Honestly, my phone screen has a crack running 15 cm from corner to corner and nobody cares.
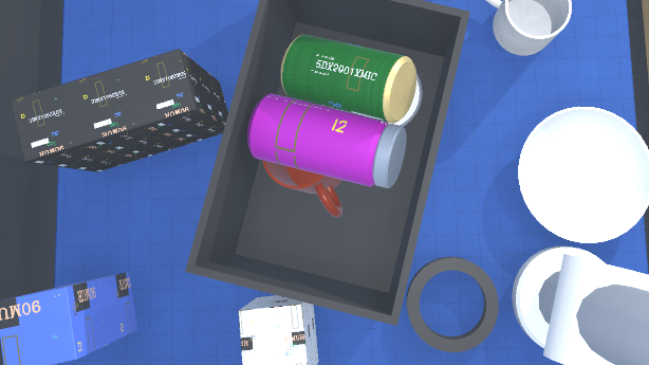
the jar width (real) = 6.3 cm
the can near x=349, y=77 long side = 13.2 cm
